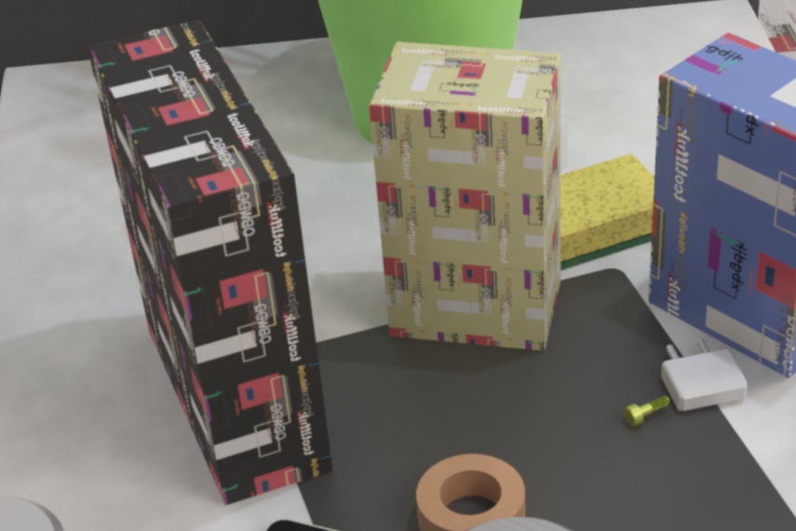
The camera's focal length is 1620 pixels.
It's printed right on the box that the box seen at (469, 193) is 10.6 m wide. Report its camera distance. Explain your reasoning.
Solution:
10.6 m can't be right, so I'll go by the picture.
Actual size ≈ 10.6 cm
Endpoints: (377, 195), (560, 195)
Size in the image = 560 − 377 = 183 px
Depth = focal length × actual size ÷ size in the image = 1620 × 10.6 ÷ 183 = 93.8 cm
